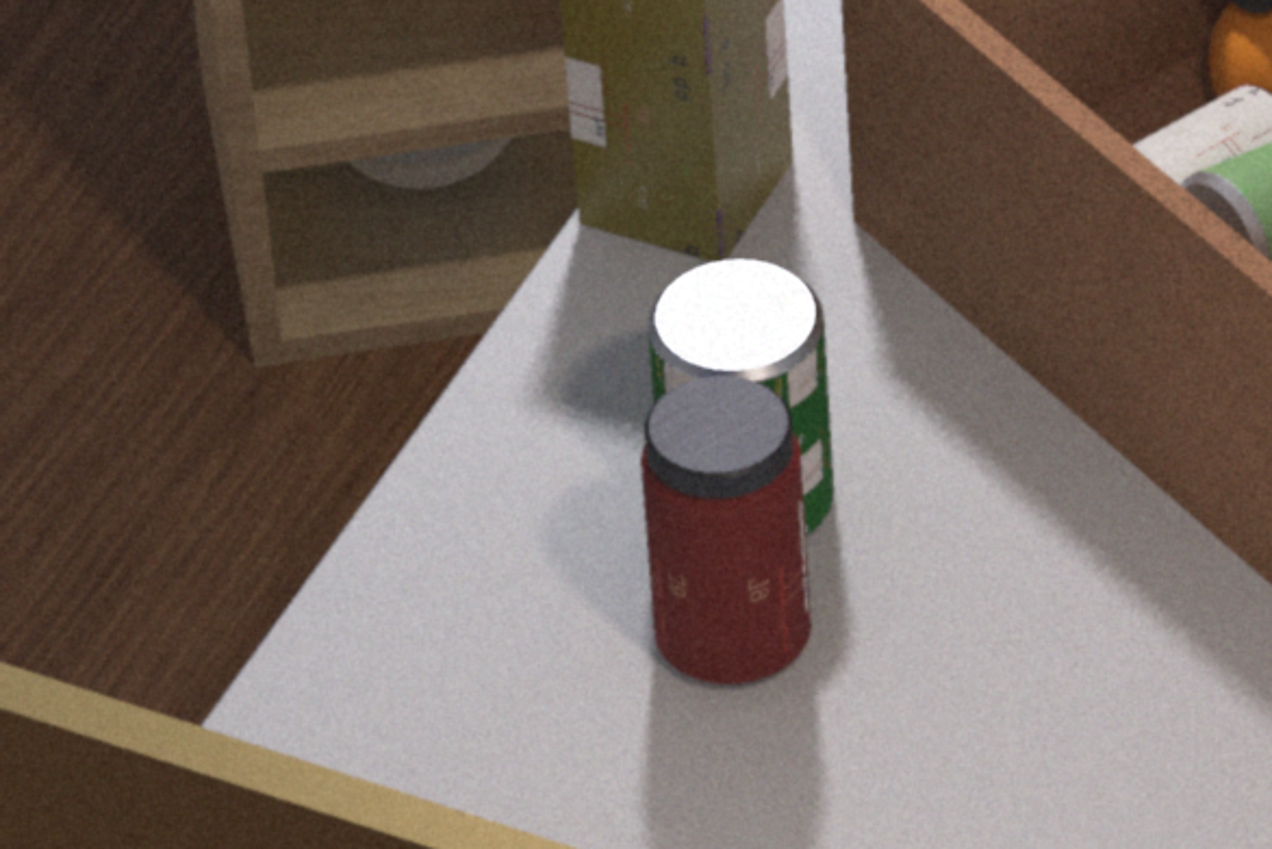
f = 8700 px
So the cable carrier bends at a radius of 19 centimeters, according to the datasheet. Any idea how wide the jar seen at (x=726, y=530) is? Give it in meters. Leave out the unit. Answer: 0.06
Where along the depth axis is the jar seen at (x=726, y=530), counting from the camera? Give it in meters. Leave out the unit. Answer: 3.57
